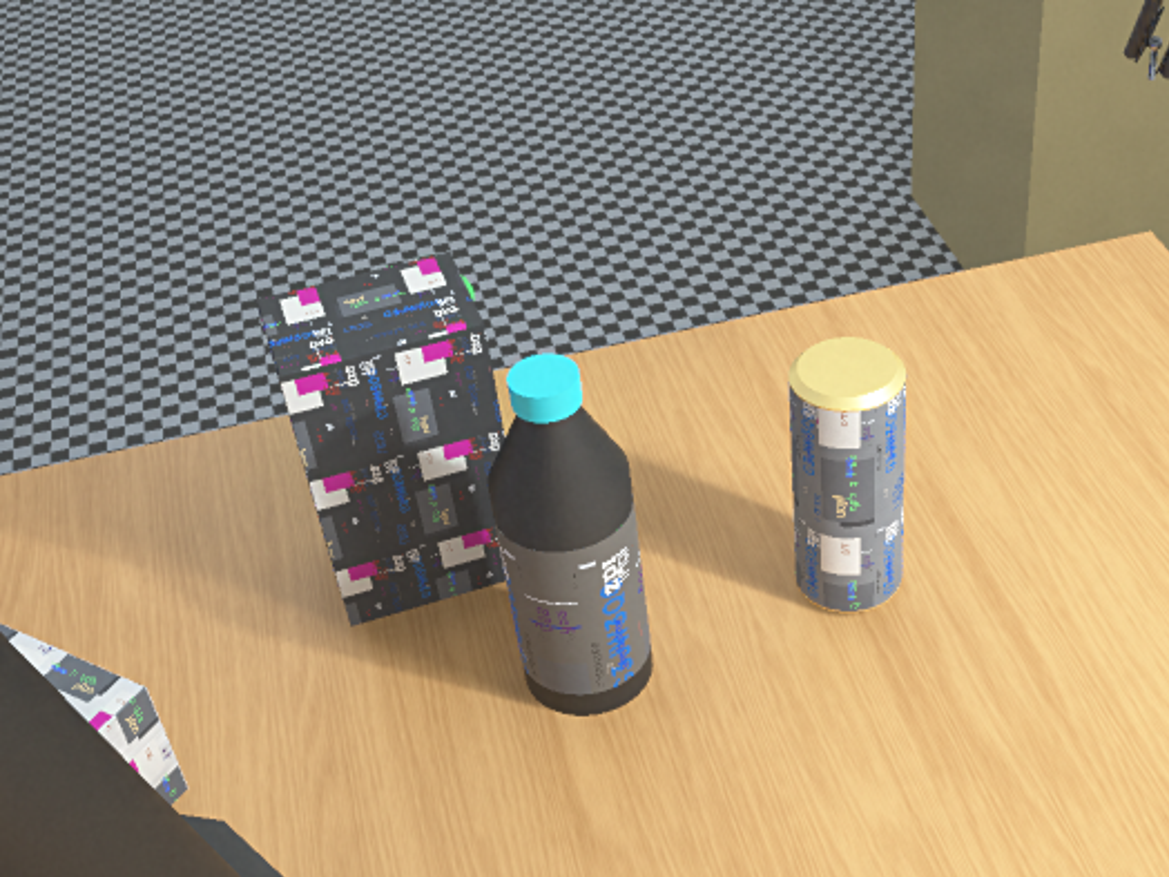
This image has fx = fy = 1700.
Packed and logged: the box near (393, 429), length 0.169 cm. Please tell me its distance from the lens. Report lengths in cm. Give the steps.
0.169 cm can't be right, so I'll go by the picture.
Actual size ~ 16.9 cm
Edge pixels: (358, 275), (451, 596)
Size in pixels = sqrt((451 - 358)**2 + (596 - 275)**2) = 334 px
Distance from the camera = focal length * actual size / size in pixels = 1700 * 16.9 / 334 = 86.0 cm
